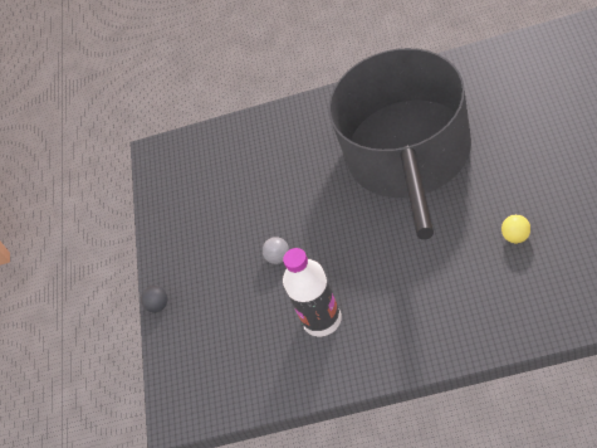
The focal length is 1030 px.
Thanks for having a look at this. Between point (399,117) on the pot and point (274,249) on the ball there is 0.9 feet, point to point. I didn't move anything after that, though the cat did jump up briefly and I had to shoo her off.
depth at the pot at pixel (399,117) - 4.7 feet
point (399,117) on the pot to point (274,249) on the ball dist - 0.9 feet
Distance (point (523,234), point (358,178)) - 0.8 feet
